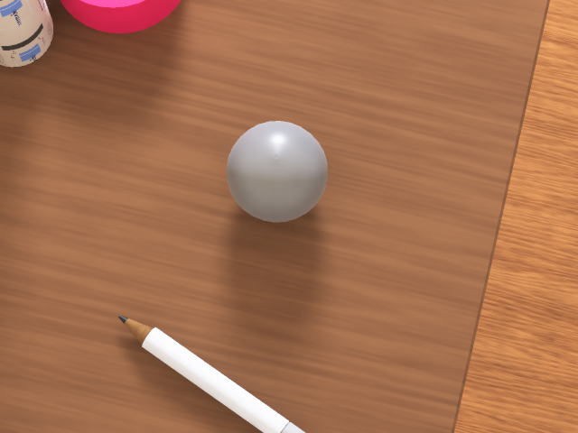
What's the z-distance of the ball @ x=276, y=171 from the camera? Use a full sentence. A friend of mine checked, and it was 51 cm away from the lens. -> Measured from the camera, the ball @ x=276, y=171 is 51 cm away.
